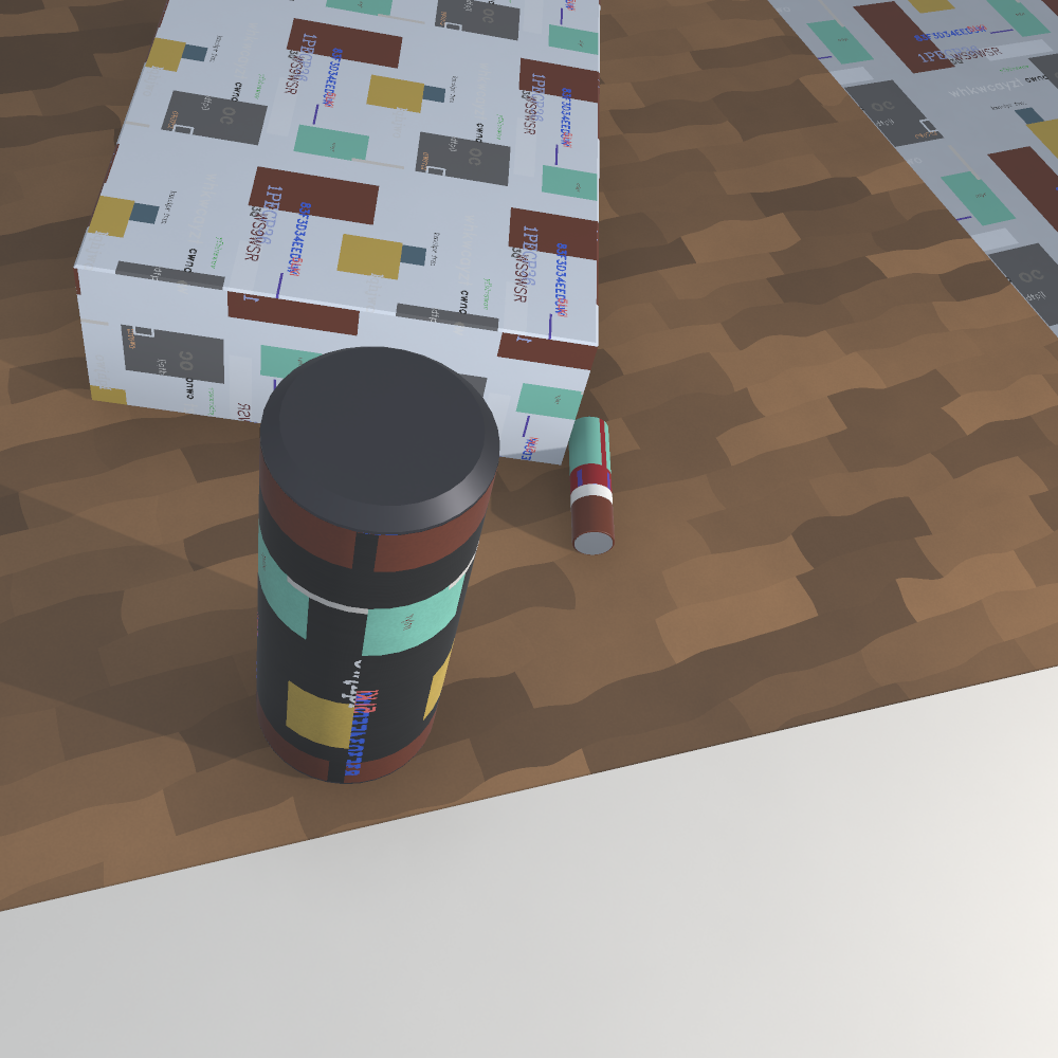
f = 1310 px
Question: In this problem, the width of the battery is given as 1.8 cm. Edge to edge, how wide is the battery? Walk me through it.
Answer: Real span = 1.8 cm (as stated)
Answer: 1.8 cm
